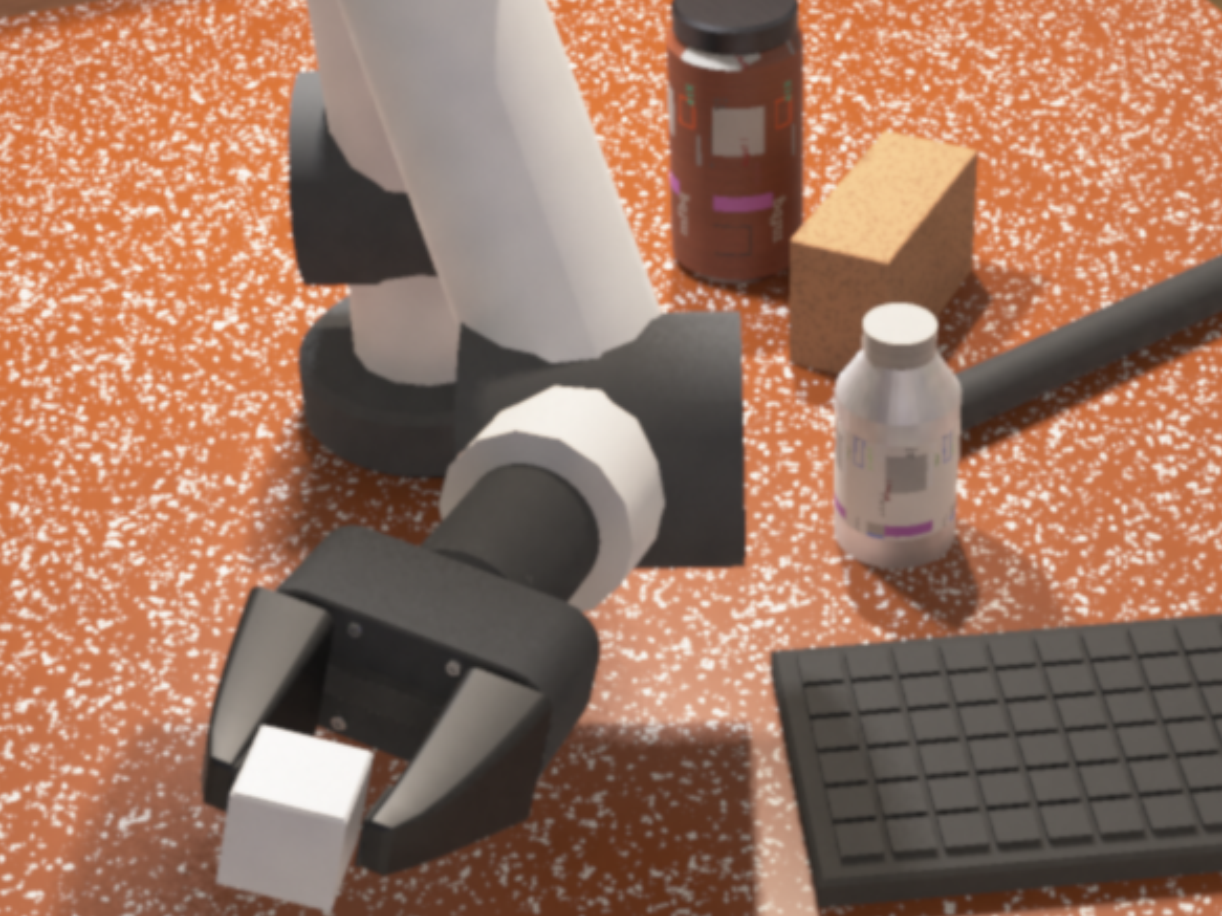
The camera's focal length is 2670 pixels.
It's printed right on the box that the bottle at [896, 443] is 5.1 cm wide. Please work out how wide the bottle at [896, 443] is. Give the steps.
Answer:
Actual span = 5.1 cm (given)
So the width is 5.1 cm.
